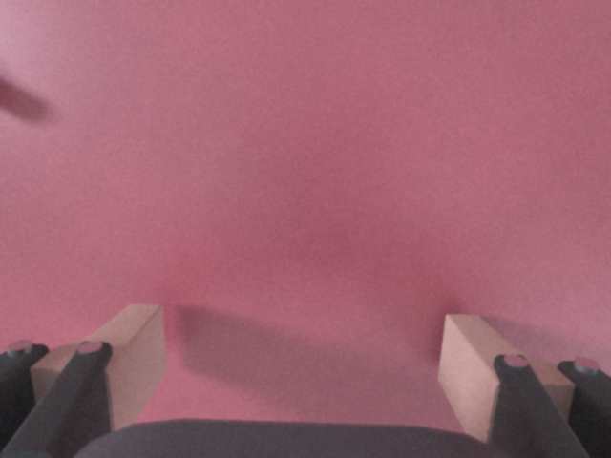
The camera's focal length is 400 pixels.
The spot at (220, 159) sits 108 millimetres from the camera.
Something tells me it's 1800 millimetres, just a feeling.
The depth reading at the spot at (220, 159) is 108 millimetres.
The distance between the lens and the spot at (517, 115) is 102 millimetres.
